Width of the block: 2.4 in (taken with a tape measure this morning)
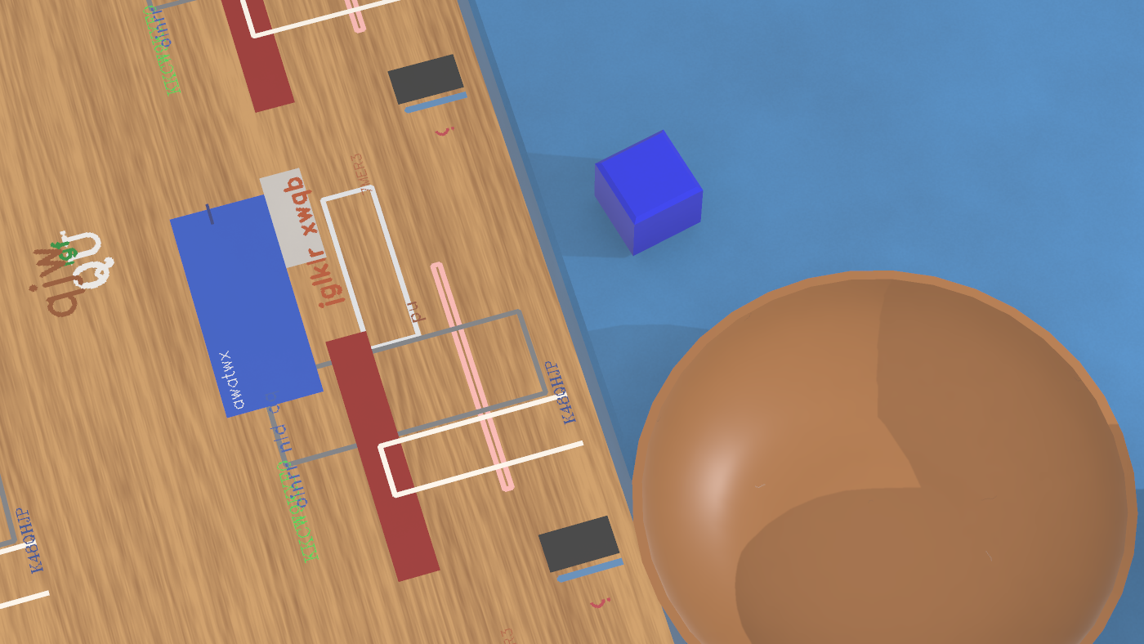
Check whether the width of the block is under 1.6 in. nope
